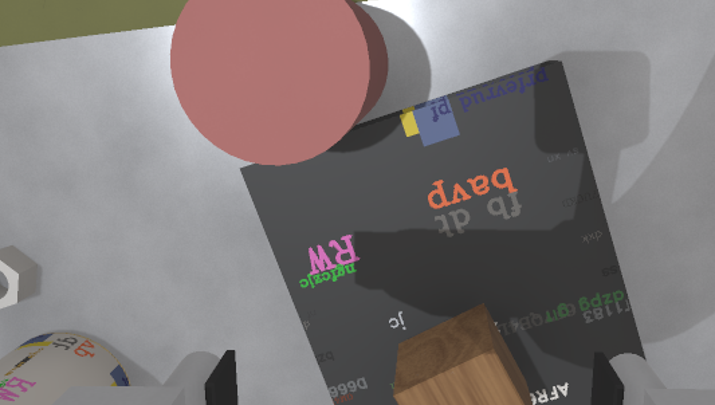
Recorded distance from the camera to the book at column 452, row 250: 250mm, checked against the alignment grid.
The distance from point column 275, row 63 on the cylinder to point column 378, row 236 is 97mm.
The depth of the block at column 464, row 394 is 219mm.
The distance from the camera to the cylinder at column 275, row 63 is 182mm.
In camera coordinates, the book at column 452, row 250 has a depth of 250mm.
